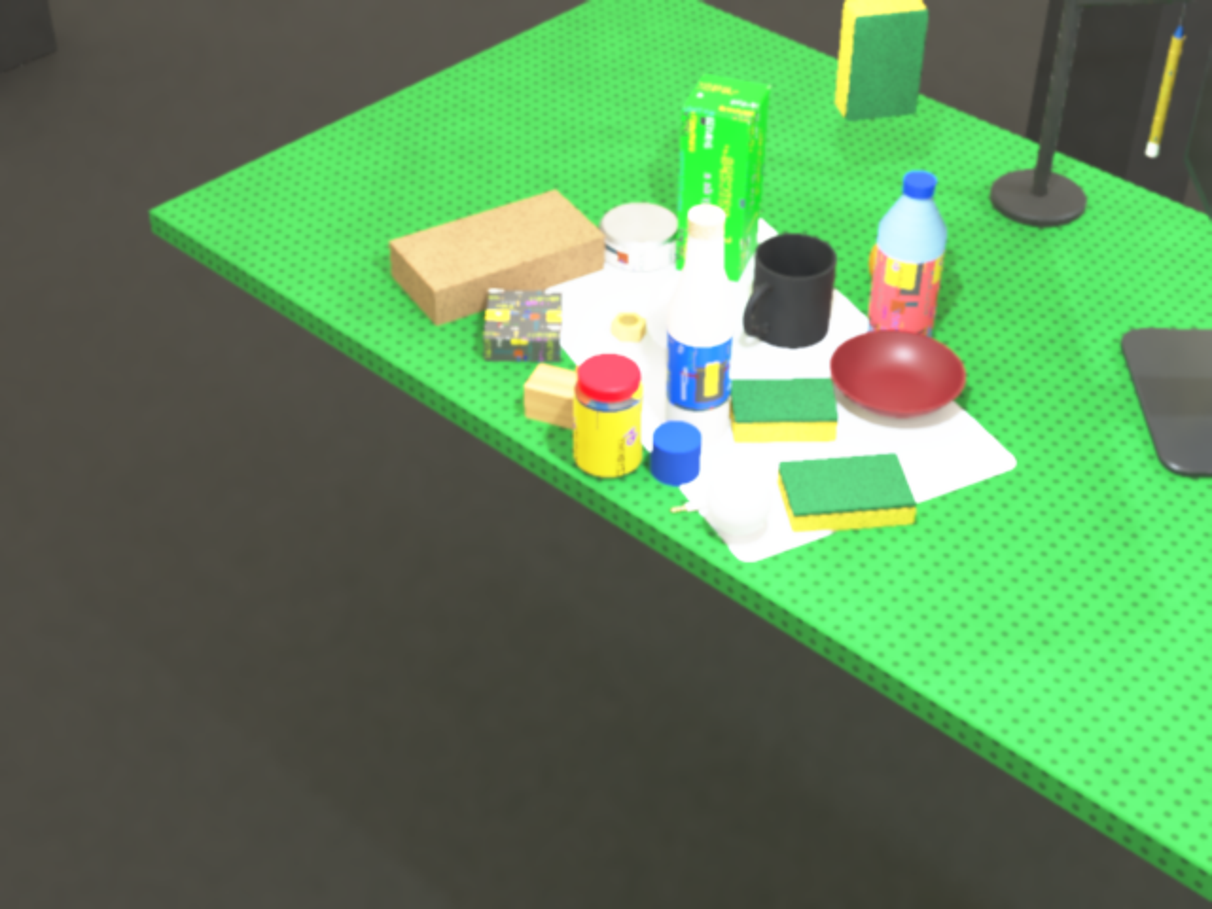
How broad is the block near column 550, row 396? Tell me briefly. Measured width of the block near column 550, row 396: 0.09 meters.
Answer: 0.09 meters, going by the figure you gave.
